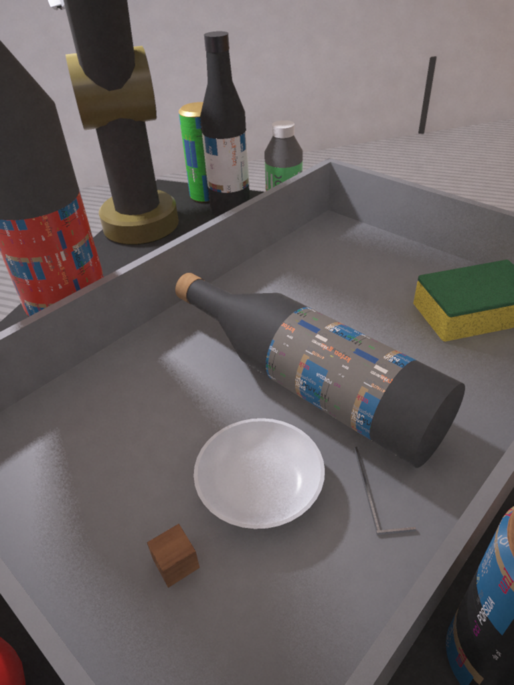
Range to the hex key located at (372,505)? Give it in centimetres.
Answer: approx. 40 centimetres
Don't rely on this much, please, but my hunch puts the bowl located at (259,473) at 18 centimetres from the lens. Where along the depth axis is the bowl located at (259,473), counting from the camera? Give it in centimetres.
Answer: approx. 43 centimetres
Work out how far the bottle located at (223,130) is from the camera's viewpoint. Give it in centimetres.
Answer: approx. 69 centimetres
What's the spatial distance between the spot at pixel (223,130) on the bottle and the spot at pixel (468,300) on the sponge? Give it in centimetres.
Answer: approx. 38 centimetres
